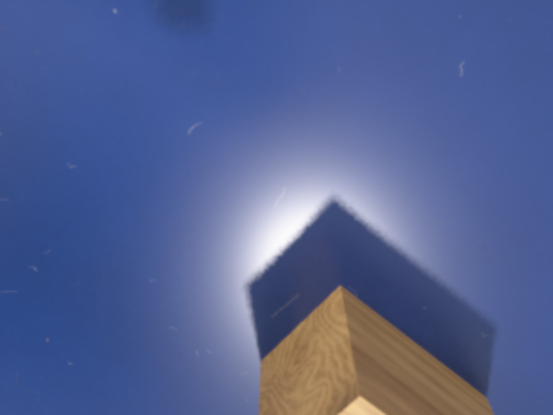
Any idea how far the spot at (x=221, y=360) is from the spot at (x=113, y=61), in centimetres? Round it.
11 cm.

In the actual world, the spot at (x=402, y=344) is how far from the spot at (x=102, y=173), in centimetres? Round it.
12 cm.

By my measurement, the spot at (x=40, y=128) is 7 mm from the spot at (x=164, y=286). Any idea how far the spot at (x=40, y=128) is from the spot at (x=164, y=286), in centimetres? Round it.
7 mm can't be right. It looks like about 7 cm.

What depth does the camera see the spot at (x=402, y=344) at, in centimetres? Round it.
23 cm.

